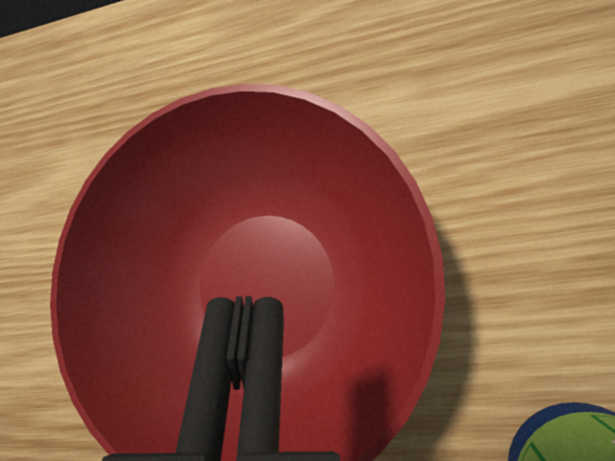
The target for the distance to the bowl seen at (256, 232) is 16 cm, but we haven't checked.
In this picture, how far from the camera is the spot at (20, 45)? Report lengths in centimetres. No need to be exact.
approximately 27 cm
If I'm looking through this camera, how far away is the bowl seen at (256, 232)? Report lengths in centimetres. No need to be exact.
approximately 21 cm
